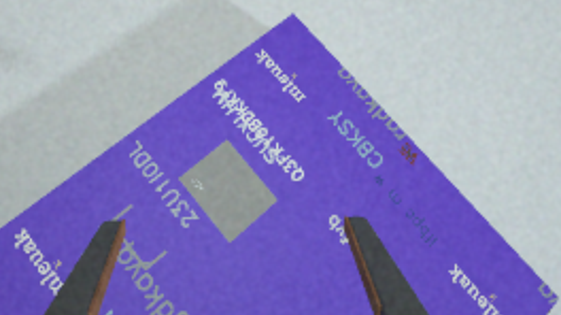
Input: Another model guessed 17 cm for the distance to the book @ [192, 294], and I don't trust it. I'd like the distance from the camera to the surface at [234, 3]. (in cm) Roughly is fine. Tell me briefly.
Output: That's 24 cm.
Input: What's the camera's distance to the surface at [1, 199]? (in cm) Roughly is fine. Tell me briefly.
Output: The camera is 20 cm from the surface at [1, 199].
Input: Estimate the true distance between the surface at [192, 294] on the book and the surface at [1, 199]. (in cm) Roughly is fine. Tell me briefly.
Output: Around 9 cm, point to point.
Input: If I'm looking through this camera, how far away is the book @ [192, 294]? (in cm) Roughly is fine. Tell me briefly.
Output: About 19 cm from the camera.
